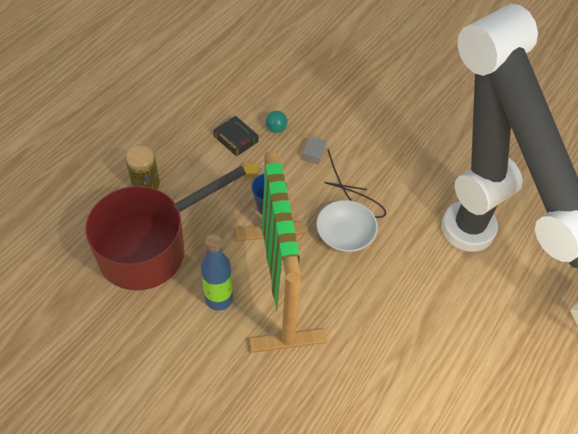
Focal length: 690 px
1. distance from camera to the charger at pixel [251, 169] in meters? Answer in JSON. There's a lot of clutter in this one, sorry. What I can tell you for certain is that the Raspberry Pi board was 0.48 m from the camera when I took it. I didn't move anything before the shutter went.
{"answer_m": 1.66}
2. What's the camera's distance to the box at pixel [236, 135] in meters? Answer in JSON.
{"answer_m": 1.71}
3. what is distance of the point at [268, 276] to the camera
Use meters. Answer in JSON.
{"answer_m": 1.52}
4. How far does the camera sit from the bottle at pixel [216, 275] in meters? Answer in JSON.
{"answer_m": 1.35}
